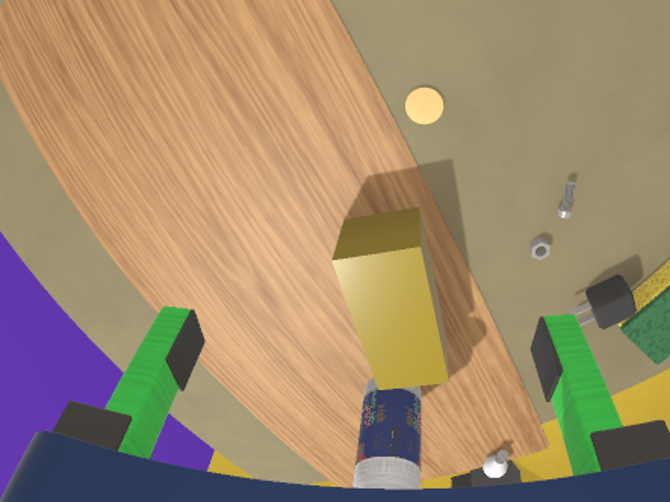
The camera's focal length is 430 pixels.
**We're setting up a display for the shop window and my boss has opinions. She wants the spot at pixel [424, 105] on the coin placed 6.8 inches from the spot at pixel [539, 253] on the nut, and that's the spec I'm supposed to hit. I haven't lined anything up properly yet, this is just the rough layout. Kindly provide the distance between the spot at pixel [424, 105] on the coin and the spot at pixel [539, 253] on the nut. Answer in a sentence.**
That's roughly 5.1 inches.

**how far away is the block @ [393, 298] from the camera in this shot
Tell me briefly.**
9.9 inches from the camera.

